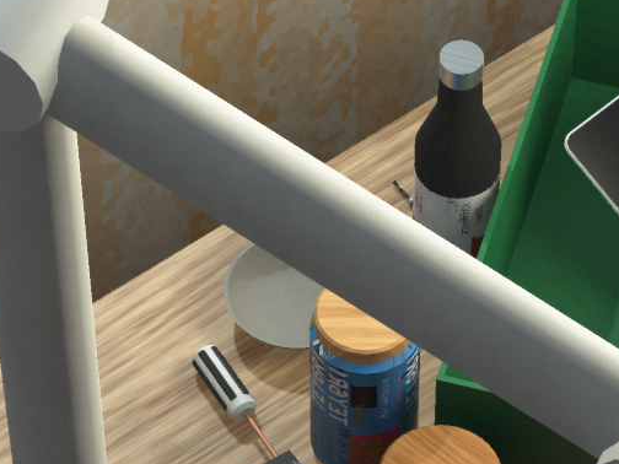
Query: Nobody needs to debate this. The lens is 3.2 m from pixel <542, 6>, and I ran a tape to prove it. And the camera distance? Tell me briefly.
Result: 3.2 m, as you mentioned.
